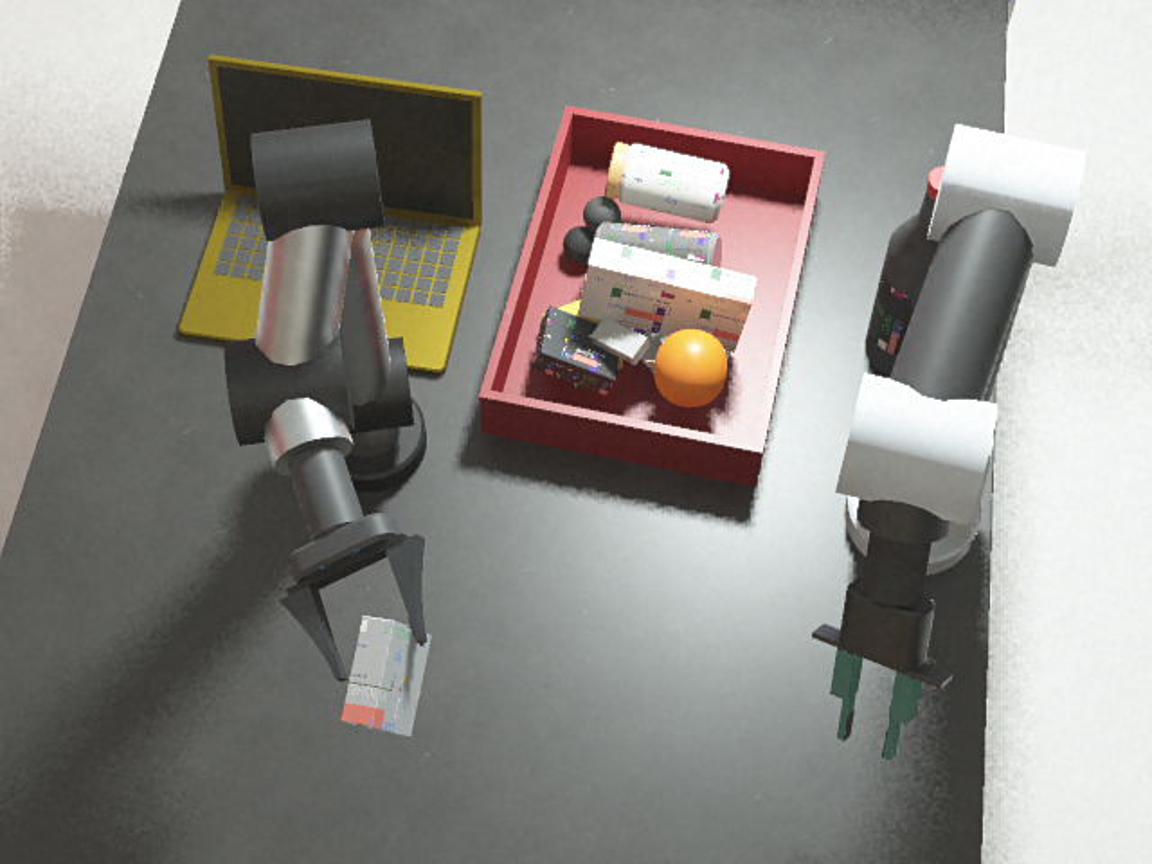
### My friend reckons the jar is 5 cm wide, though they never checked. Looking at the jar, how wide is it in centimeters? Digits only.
6

